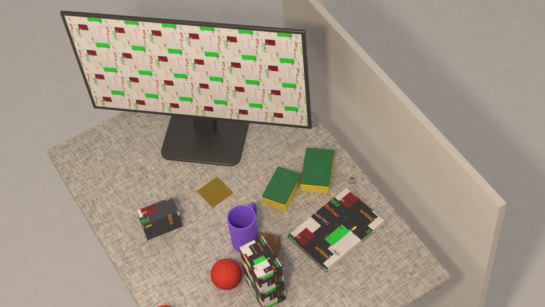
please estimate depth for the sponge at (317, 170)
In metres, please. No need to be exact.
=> 2.5 m
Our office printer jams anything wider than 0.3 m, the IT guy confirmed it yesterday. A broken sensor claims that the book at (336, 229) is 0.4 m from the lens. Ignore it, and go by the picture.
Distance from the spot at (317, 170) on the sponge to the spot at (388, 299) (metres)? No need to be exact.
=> 0.4 m
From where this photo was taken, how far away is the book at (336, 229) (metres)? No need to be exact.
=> 2.4 m
